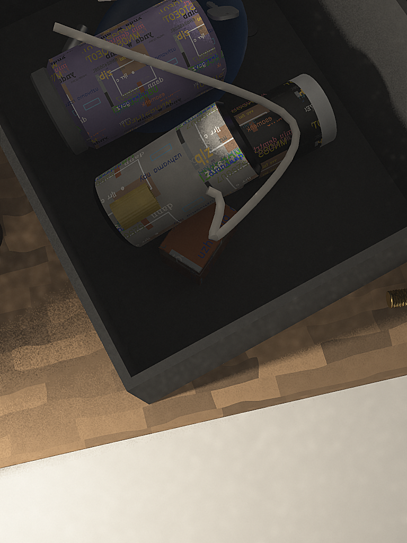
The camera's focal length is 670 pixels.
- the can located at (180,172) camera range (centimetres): 49.8
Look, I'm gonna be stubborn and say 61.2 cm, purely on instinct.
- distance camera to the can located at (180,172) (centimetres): 49.8
